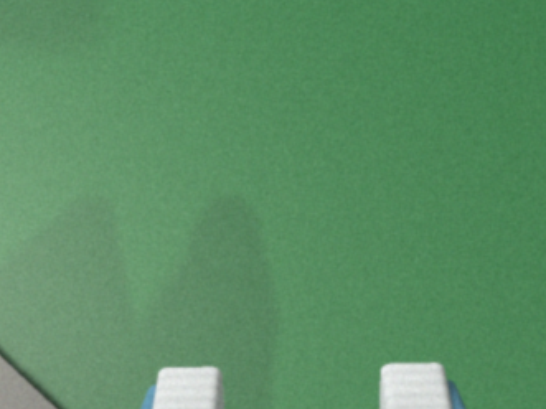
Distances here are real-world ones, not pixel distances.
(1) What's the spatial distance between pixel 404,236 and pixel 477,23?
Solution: 49 millimetres
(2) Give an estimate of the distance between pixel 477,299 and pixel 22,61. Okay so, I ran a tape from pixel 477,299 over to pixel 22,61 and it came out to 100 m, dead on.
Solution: That 100 m doesn't fit this picture. I'd estimate 105 millimetres.
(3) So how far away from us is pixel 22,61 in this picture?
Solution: 227 millimetres
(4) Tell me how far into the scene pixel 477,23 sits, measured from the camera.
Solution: 220 millimetres
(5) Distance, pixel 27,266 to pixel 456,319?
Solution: 82 millimetres
